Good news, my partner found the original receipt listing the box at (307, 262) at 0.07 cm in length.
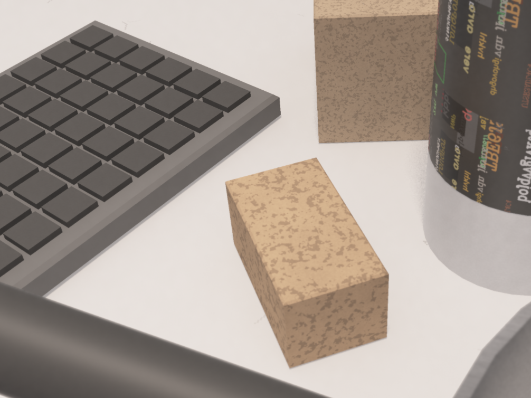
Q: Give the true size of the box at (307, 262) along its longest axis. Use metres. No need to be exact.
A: About 0.07 m, going by the photo. Is 0.07 cm a typo?
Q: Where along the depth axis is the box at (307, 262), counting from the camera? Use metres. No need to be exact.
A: Maybe 0.28 m.
